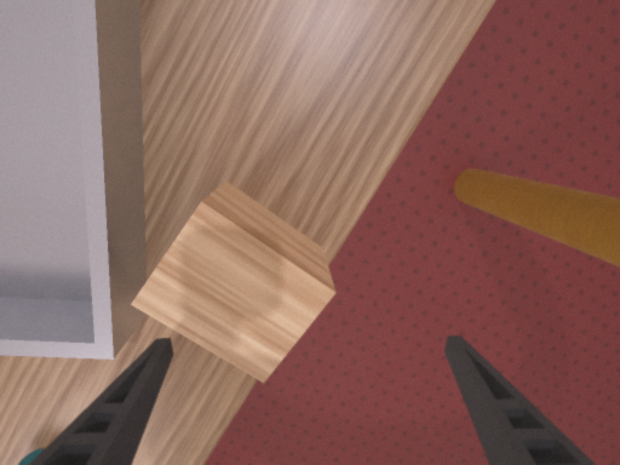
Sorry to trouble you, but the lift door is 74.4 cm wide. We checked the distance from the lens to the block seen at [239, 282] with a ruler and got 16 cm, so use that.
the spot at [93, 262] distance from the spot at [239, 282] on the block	6.8 cm
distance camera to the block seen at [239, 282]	16 cm
